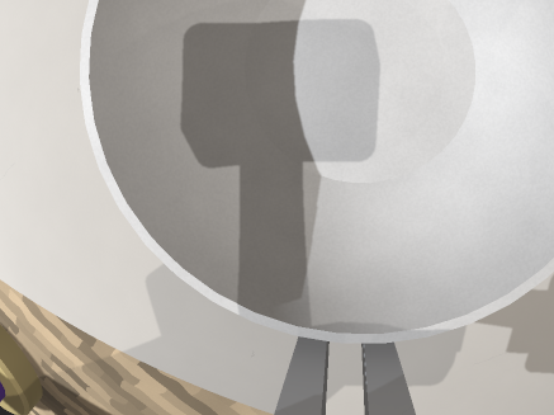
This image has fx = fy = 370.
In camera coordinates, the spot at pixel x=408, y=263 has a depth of 0.09 meters.
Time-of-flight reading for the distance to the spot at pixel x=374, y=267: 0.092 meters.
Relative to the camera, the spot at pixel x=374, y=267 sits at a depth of 0.092 meters.
